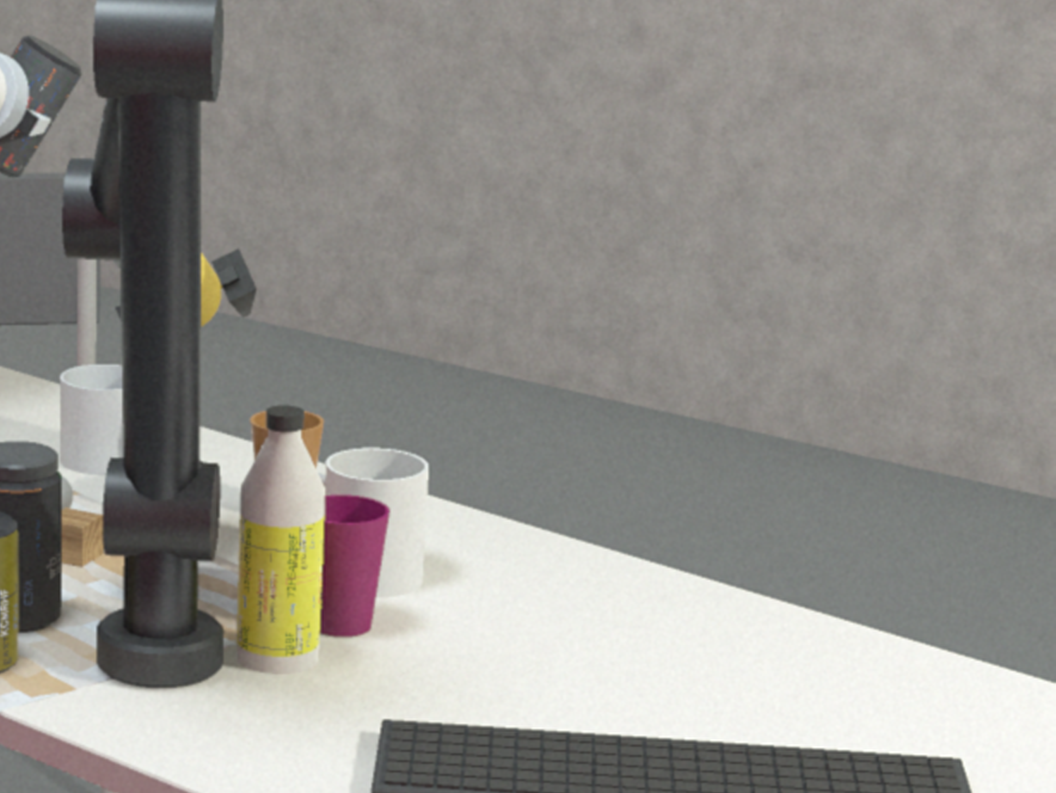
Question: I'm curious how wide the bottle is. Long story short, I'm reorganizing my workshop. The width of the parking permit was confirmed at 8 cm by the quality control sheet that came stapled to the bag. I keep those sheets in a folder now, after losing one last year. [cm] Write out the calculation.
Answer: Distance from the camera: about 226.2 cm
Endpoints: (240, 538), (323, 541)
Span in pixels = sqrt((323 - 240)^2 + (541 - 538)^2) = 83 px
Focal length: about 2850 px
Real span = distance from the camera * span in pixels / focal length = 226.2 * 83 / 2850 = 6.6 cm
